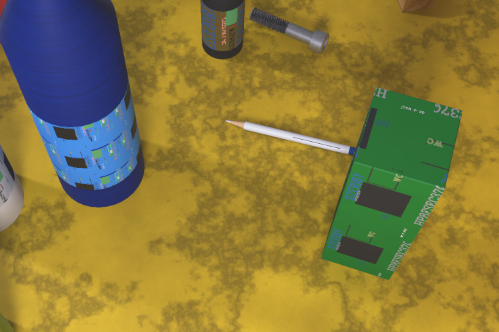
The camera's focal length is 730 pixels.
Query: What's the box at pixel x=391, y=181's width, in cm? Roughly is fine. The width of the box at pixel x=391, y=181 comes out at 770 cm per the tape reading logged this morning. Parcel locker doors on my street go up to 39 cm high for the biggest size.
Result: 770 cm can't be right. It looks like about 7 cm.
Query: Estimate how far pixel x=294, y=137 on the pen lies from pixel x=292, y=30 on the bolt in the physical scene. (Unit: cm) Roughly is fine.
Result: around 13 cm
